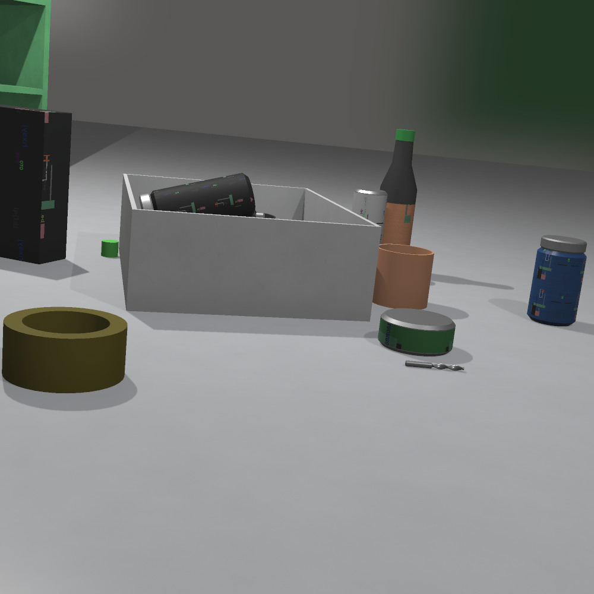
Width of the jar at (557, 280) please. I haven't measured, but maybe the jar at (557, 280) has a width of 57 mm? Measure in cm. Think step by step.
Distance ~ 117.1 cm
Opposite edges: (532, 276), (582, 284)
Apparent span = sqrt((582 - 532)**2 + (284 - 276)**2) = 51 px
Focal length ~ 880 px
Physical span = distance * apparent span / focal length = 117.1 * 51 / 880 = 6.8 cm
